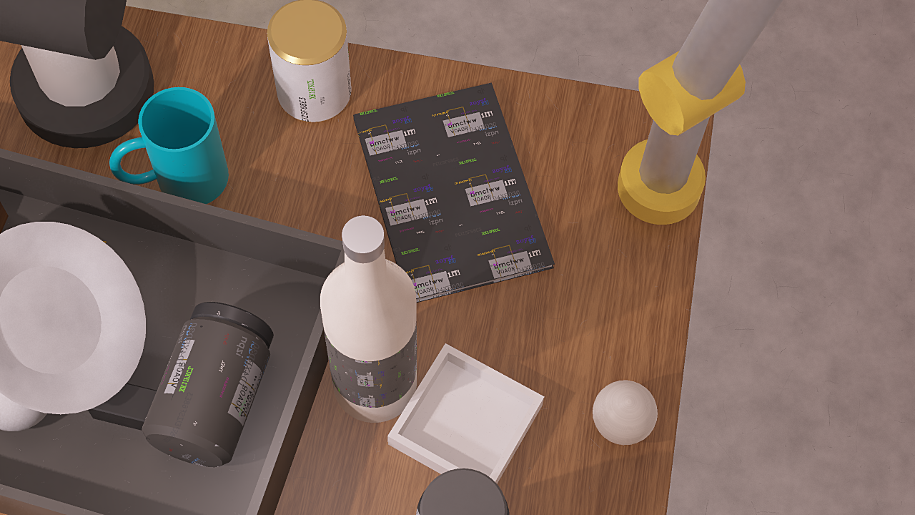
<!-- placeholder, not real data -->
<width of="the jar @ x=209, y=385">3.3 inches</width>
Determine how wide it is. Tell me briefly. Approximately 3.1 inches.
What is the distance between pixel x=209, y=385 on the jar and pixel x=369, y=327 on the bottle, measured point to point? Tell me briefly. Around 7.2 inches, point to point.
